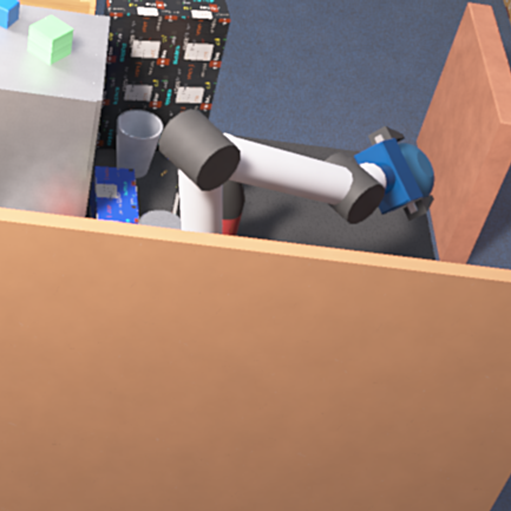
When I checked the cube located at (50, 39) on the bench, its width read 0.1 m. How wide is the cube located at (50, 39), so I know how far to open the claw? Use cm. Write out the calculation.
Physical size = 10.0 cm (as stated)
Answer: 10.0 cm
